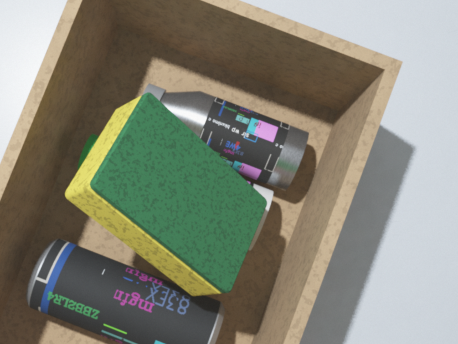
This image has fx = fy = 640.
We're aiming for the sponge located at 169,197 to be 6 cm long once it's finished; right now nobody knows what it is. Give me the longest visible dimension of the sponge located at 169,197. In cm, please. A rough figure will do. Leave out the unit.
11
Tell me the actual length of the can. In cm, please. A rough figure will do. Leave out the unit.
13
